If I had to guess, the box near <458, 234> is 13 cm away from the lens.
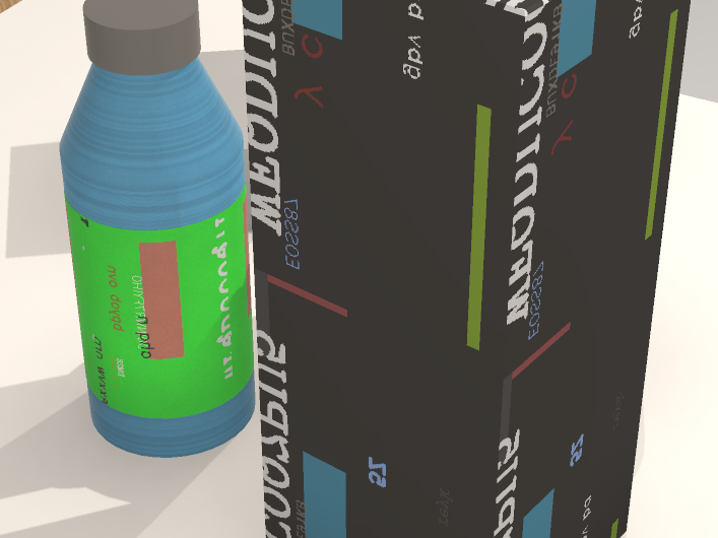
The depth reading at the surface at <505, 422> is 37.3 cm.
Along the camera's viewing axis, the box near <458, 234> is 35.3 cm out.
